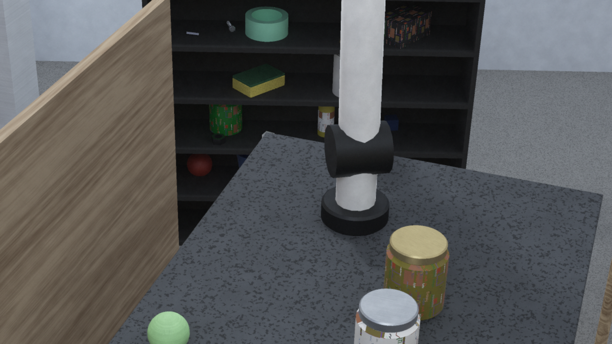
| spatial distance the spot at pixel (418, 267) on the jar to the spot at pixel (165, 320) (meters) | 0.35 |
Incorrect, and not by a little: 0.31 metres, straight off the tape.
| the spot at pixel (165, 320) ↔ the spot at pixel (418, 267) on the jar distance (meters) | 0.31 |
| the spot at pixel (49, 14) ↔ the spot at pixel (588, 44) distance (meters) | 1.66 |
